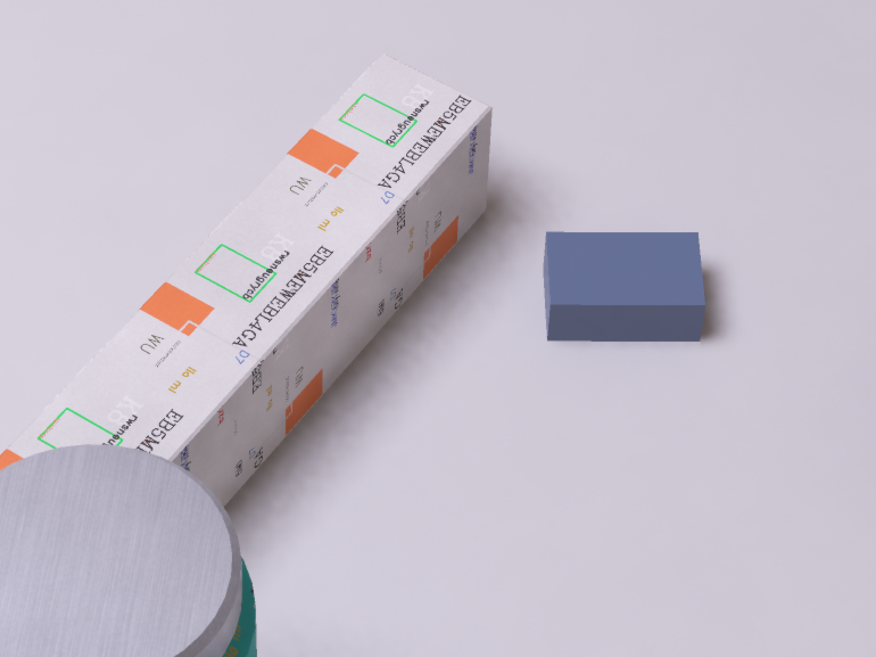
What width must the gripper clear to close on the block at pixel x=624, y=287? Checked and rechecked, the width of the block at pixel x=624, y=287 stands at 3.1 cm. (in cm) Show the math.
Actual size: about 3.1 cm (given)
There's nothing to calculate: the width is 3.1 cm.
